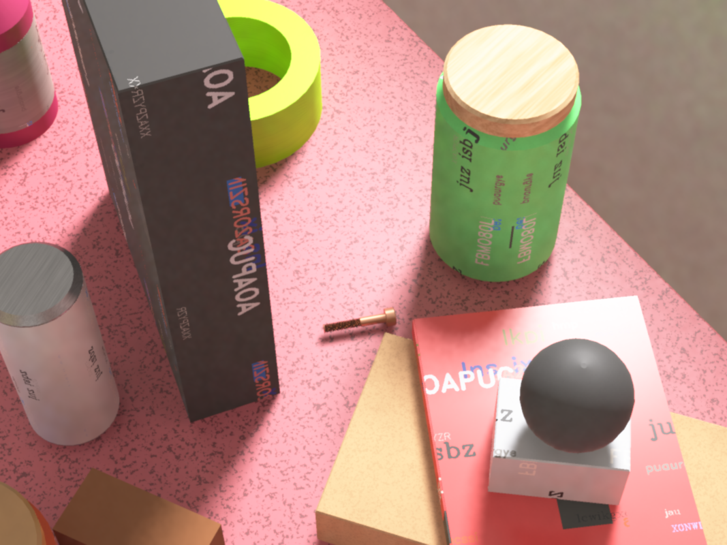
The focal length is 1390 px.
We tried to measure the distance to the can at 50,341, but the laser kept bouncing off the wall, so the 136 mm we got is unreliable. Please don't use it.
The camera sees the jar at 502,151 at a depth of 762 mm.
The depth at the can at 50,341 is 714 mm.
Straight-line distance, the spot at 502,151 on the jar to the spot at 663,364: 177 mm.
